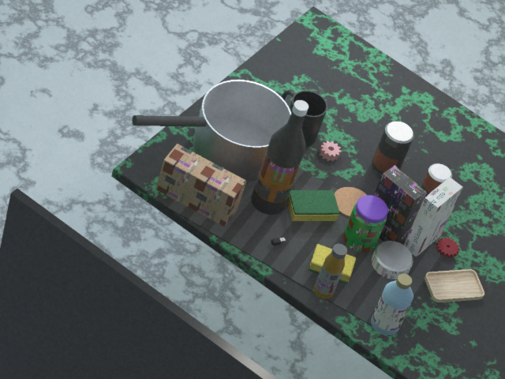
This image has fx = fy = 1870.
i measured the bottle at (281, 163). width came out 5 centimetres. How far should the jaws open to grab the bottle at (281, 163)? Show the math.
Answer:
Real size ≈ 5.0 cm (your figure)
So the width is 5.0 cm.
